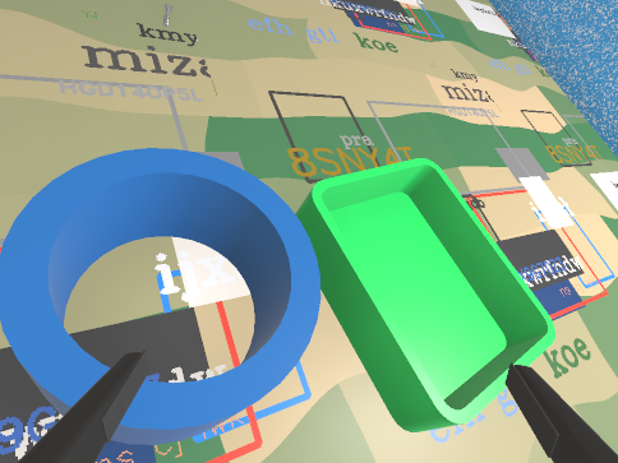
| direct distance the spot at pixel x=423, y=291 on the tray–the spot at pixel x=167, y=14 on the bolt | 24.5 cm |
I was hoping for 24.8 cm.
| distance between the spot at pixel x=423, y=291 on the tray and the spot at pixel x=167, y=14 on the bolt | 24.5 cm |
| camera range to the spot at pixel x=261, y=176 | 22.8 cm |
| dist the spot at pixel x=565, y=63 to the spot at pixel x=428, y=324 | 47.5 cm |
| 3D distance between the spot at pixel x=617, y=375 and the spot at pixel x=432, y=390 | 19 cm |
